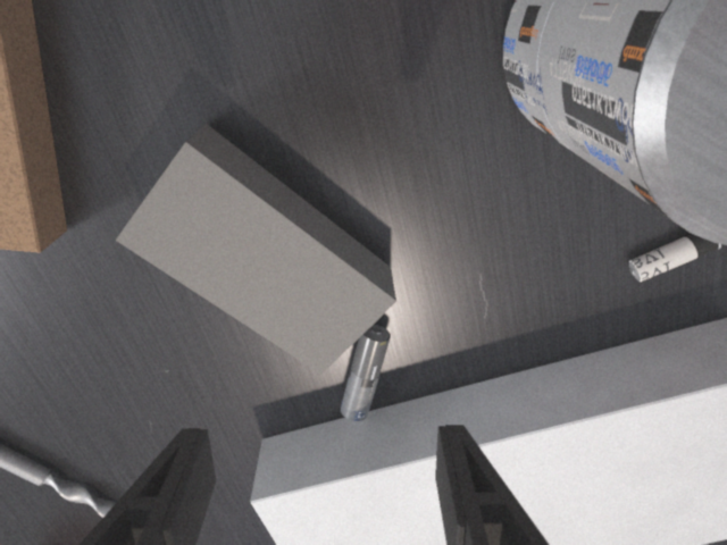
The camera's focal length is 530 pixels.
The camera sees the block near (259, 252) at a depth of 20.3 centimetres.
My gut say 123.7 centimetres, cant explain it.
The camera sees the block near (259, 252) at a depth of 20.3 centimetres.
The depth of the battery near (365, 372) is 25.1 centimetres.
